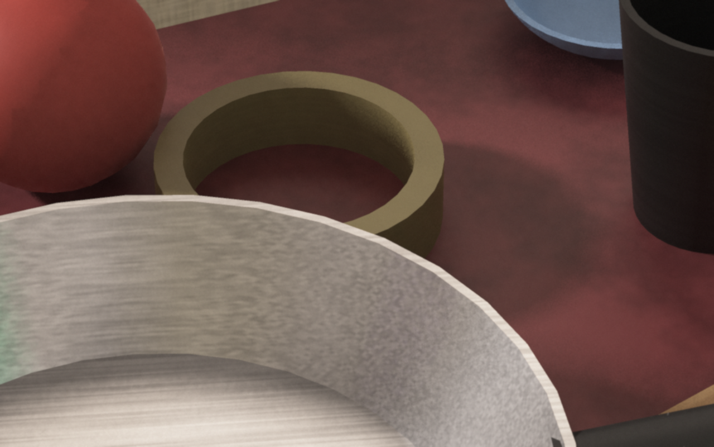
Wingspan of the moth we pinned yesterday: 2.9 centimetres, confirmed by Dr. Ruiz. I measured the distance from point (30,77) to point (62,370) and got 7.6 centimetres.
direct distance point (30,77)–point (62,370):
7.6 centimetres
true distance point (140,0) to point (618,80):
25 centimetres
